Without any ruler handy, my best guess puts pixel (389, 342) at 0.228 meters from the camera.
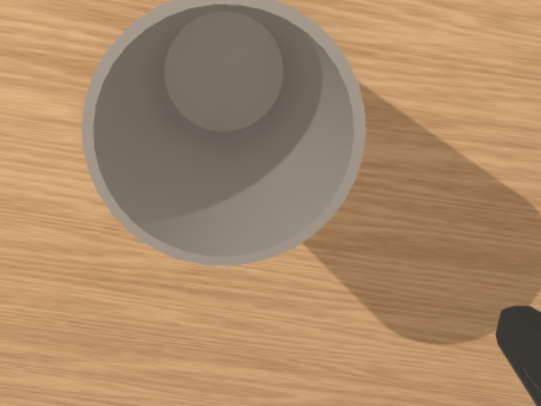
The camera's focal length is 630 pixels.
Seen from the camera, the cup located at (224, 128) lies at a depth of 0.253 meters.
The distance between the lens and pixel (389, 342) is 0.303 meters.
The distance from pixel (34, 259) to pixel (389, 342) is 0.169 meters.
